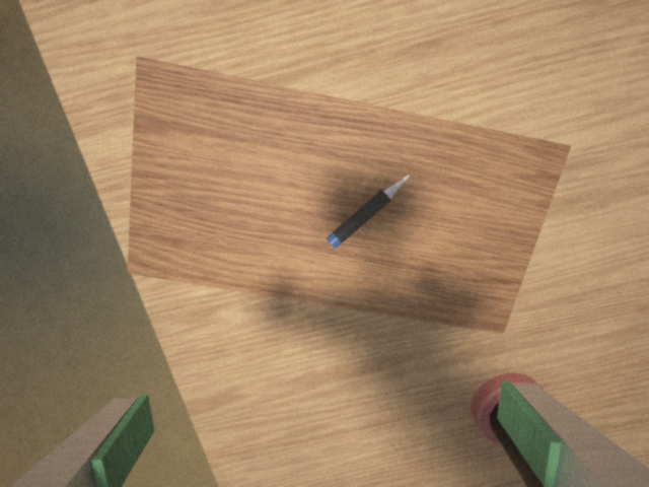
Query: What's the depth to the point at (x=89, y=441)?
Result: 80mm
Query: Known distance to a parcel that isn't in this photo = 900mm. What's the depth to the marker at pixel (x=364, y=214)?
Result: 338mm
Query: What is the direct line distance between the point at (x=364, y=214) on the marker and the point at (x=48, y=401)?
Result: 1349mm
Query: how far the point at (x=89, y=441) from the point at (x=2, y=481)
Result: 1751mm
